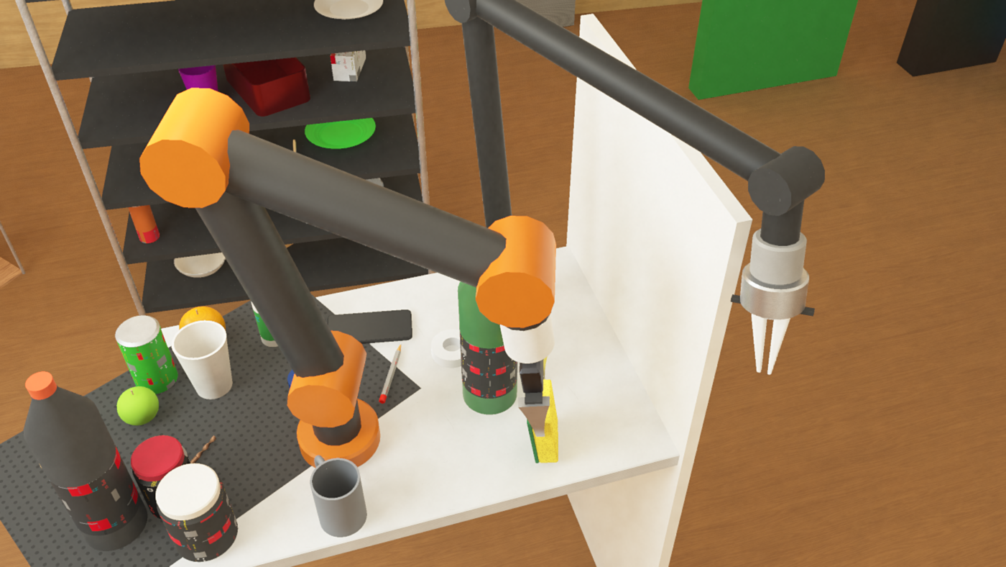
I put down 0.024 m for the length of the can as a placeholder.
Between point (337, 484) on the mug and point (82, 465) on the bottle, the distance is 0.337 m.
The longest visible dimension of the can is 0.131 m.
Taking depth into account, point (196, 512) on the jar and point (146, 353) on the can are 0.328 m apart.
